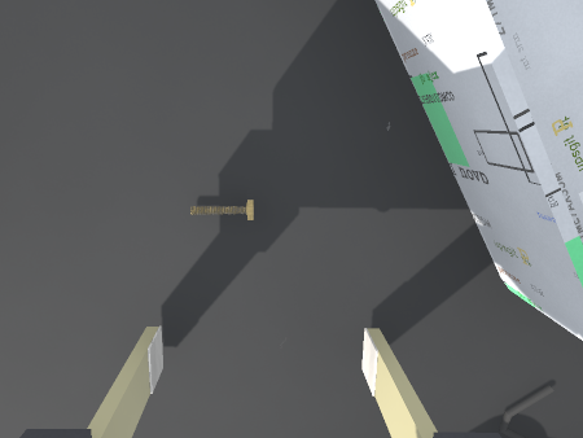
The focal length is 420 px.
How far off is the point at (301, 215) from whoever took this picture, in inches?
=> The point at (301, 215) sits about 5.8 inches away.
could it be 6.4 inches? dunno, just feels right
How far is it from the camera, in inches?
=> That's 5.8 inches.
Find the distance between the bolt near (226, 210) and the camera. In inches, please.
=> About 5.6 inches.
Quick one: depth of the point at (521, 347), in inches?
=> 6.5 inches, roughly.
